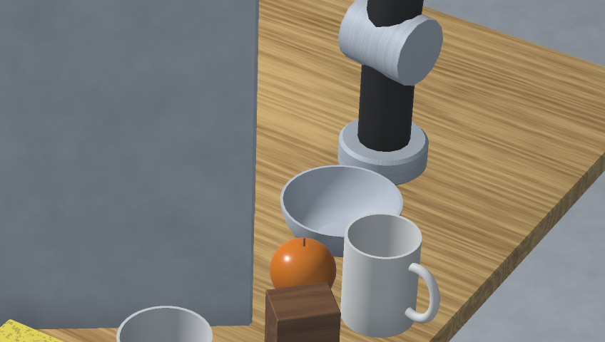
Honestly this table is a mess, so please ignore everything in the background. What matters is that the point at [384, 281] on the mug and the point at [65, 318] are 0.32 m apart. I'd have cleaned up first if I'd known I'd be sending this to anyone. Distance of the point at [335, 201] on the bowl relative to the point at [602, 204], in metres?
roughly 1.64 m
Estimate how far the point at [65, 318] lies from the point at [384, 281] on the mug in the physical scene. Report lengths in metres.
0.32 m
